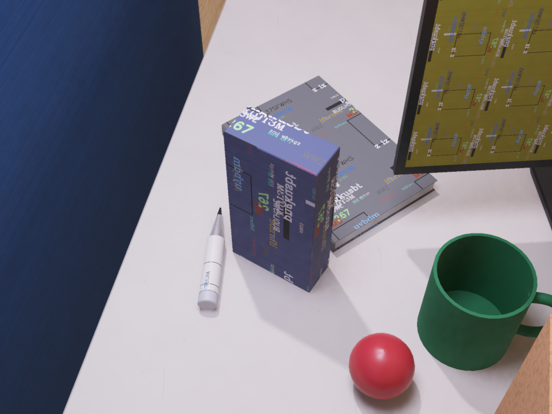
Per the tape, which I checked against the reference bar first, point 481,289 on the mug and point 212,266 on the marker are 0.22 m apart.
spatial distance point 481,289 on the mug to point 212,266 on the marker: 0.22 m
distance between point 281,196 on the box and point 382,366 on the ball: 0.141 m
